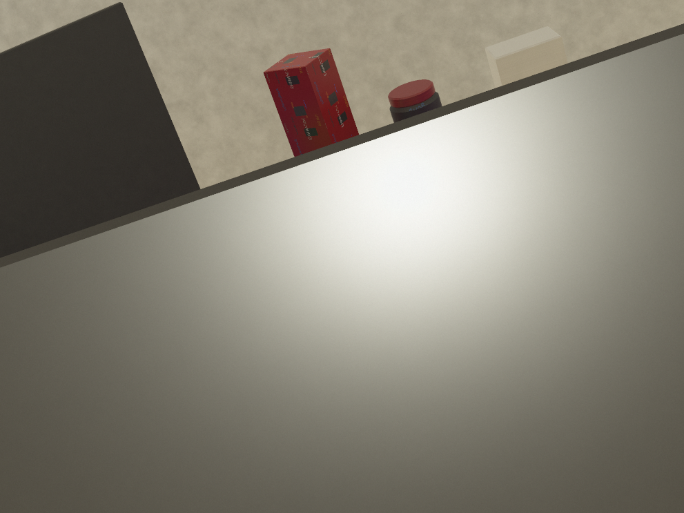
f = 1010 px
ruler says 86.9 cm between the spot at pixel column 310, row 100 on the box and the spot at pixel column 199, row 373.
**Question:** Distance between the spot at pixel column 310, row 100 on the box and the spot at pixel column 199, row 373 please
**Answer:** 86.9 cm

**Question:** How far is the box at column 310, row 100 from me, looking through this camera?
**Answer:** It's 172.6 cm away.

